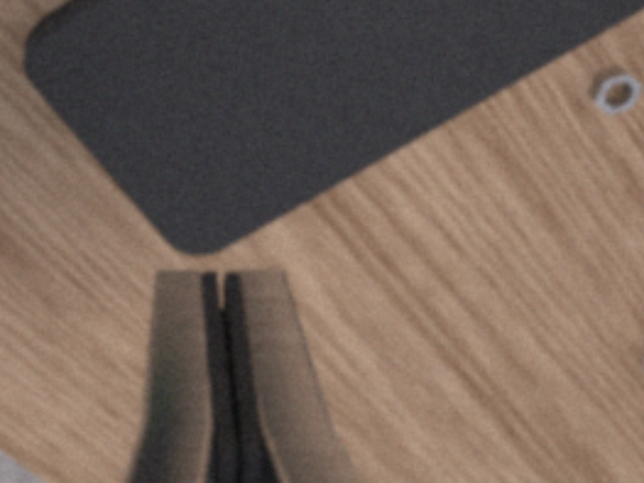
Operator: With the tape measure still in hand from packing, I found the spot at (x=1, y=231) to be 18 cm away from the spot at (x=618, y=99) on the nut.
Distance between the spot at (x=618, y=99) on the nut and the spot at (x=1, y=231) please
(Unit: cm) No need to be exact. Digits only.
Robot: 18
